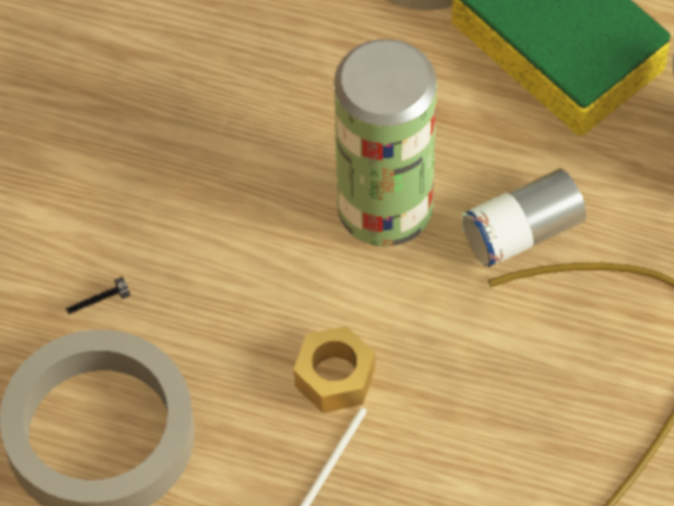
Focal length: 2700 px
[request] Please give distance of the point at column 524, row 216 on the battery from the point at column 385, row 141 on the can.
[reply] 0.11 metres
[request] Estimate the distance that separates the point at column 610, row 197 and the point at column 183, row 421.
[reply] 0.28 metres
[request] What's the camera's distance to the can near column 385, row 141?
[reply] 1.39 metres
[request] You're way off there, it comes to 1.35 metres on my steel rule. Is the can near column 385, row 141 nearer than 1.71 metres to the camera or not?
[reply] yes
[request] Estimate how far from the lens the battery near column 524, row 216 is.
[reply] 1.42 metres
